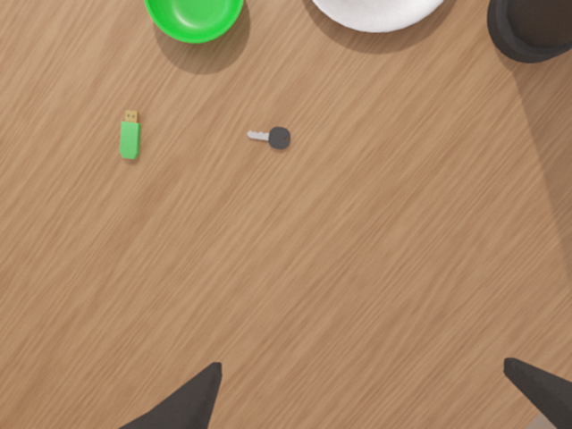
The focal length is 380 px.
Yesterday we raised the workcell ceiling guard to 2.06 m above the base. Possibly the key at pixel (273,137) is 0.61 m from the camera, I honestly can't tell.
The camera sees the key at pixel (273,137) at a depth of 0.38 m.
